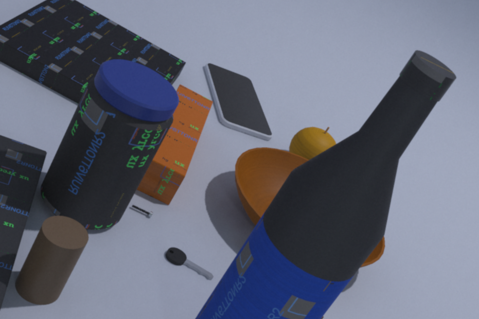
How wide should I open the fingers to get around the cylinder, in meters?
around 0.033 meters
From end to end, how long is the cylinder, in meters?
around 0.068 meters
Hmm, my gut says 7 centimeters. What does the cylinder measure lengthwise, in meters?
around 0.068 meters
